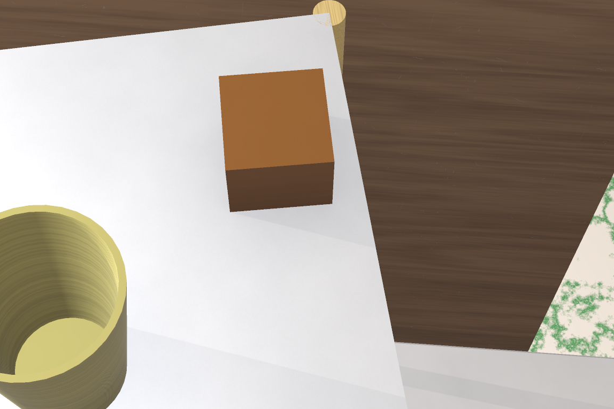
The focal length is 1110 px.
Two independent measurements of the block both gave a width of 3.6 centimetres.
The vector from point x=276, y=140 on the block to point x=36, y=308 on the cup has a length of 9.6 centimetres.
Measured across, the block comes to 3.6 centimetres.
